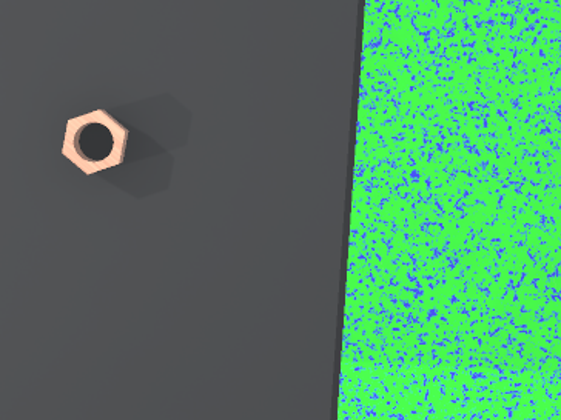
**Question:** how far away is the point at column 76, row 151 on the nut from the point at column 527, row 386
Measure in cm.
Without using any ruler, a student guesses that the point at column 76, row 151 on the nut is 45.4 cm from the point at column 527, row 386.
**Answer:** 84.2

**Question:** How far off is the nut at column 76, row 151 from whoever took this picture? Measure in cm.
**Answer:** 18.5

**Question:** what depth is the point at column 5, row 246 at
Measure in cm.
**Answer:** 19.3

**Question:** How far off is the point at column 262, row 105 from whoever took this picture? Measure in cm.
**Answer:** 19.3

